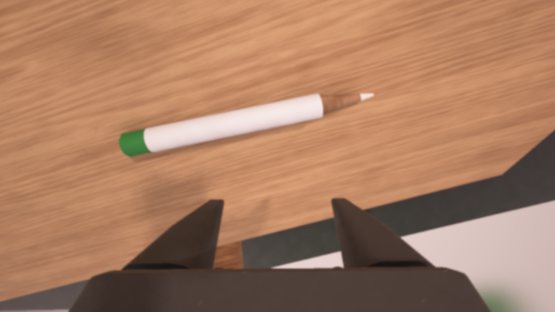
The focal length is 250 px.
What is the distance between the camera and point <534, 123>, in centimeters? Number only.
21.8
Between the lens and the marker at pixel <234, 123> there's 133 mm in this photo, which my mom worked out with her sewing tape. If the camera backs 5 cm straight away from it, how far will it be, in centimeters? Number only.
18.3
